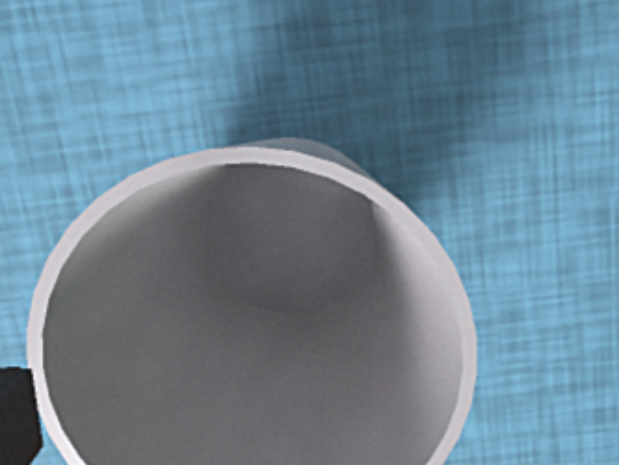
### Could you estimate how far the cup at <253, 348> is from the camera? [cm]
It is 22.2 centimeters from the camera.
22.2 centimeters.

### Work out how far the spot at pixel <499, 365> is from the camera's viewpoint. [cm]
It's 25 centimeters away.

